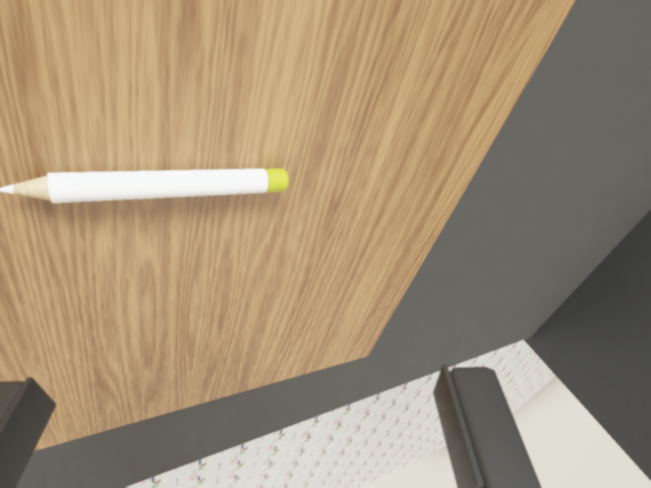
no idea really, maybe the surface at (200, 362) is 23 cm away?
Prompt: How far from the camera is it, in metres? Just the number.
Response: 0.265

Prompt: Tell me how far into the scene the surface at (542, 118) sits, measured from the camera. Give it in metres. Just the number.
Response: 0.246

